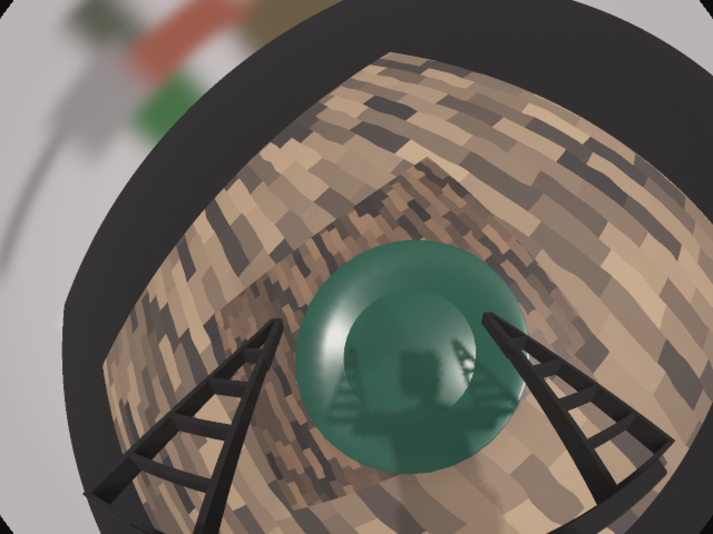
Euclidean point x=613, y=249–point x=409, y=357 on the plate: 26.7 centimeters
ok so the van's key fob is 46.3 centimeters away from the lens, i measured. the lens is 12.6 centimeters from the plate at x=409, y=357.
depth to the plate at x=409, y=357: 12.6 centimeters
